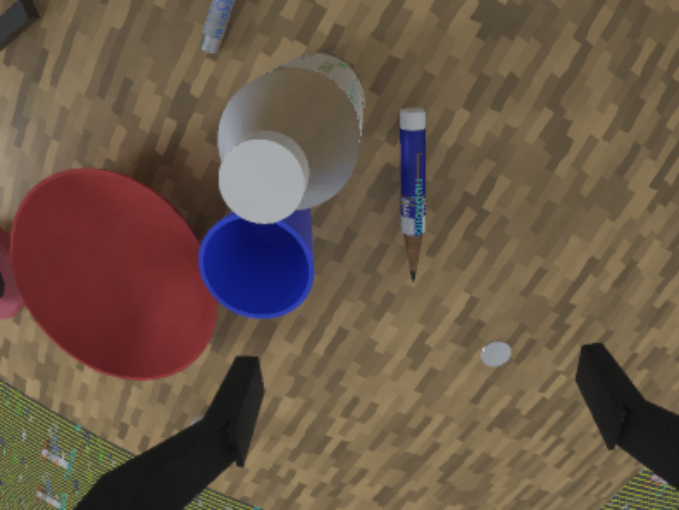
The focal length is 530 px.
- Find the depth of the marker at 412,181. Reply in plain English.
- It's 345 mm away.
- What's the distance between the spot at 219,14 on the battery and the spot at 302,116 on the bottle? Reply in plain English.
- Somewhere around 161 mm.
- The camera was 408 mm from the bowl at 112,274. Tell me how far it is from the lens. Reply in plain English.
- Based on your figure, 408 mm.
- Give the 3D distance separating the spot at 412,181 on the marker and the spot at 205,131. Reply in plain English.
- Straight line: 148 mm.
